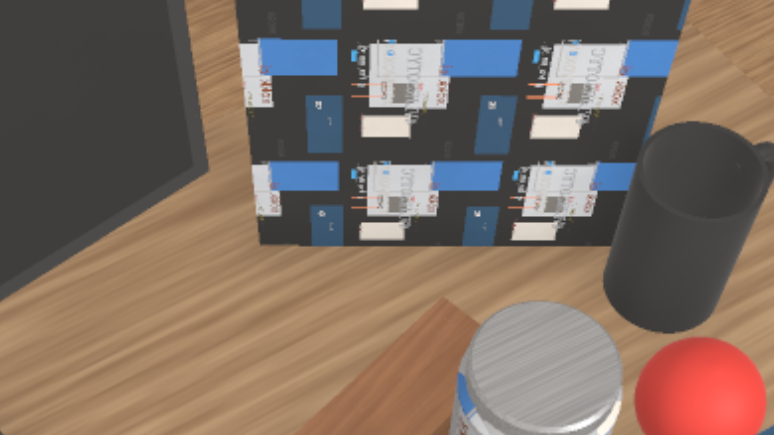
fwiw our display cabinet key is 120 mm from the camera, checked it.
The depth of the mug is 645 mm.
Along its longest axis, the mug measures 120 mm.
